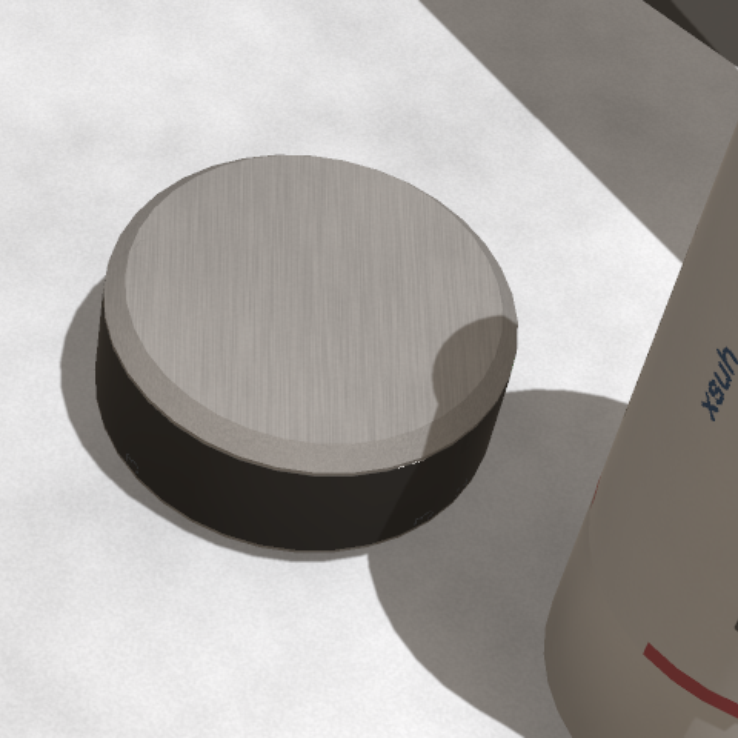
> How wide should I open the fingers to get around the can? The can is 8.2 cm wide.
Based on your figure, 8.2 cm.
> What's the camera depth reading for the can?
Depth: 46.3 cm.
